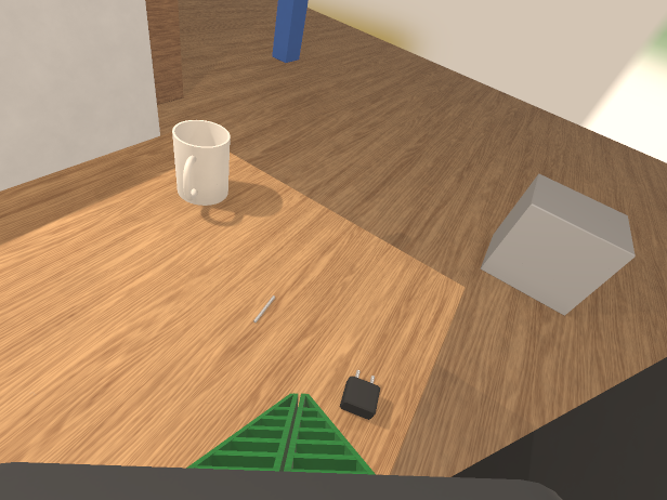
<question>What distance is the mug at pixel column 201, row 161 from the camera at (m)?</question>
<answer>Approx. 0.535 m</answer>
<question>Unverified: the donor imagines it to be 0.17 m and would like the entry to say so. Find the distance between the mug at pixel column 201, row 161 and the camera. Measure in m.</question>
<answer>Approx. 0.535 m</answer>
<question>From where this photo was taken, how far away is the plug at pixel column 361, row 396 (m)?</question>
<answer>Approx. 0.399 m</answer>
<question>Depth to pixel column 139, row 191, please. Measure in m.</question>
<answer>Approx. 0.581 m</answer>
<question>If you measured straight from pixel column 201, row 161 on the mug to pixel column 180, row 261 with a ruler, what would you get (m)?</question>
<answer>Approx. 0.154 m</answer>
